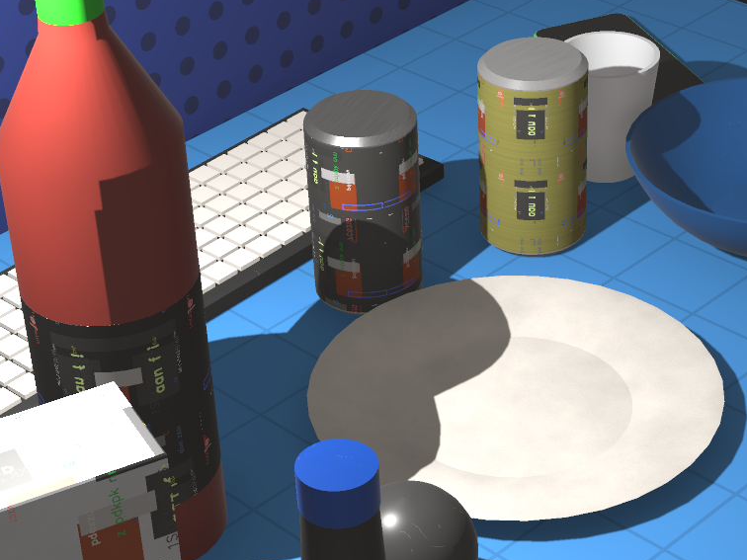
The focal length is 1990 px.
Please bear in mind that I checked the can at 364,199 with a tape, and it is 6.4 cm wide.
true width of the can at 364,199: 6.4 cm.
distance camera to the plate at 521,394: 111 cm.
